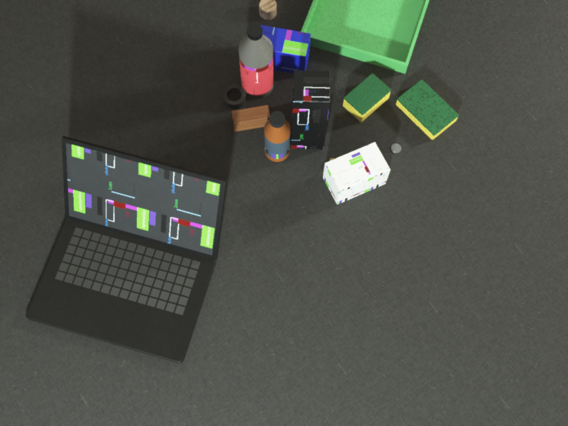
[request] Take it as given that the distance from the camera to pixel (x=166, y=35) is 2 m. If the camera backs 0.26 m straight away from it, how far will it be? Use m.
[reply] That would be 2.26 m.
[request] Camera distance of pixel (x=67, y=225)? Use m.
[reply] Depth: 1.79 m.
